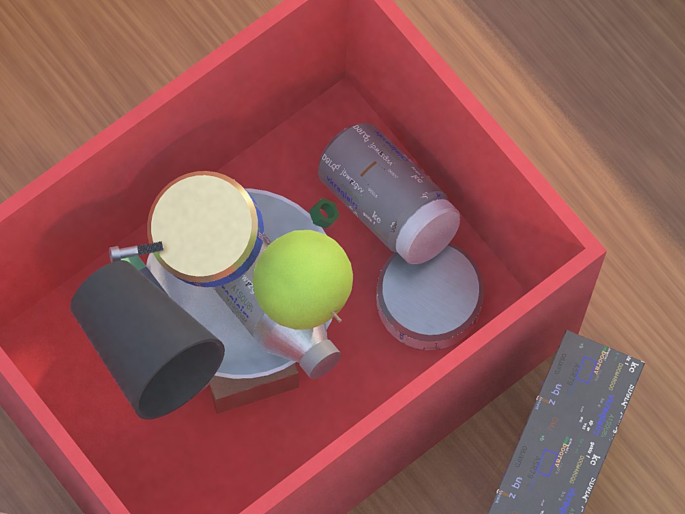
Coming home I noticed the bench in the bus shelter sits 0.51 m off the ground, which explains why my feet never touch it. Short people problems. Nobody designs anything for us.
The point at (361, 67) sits 2.17 m from the camera.
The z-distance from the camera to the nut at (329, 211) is 2.1 m.
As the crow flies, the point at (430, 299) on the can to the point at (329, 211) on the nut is 0.11 m.
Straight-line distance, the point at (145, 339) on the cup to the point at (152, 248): 0.1 m.
